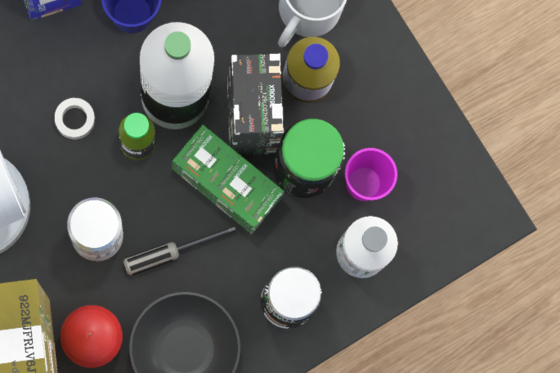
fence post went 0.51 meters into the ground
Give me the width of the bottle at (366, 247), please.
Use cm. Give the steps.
Distance from the camera ~ 231.9 cm
Edge pixels: (348, 229), (385, 266)
Size in pixels = sqrt((385 - 348)**2 + (266 - 229)**2) = 52 px
Focal length ~ 1890 px
Real size = distance from the camera * size in pixels / focal length = 231.9 * 52 / 1890 = 6.4 cm
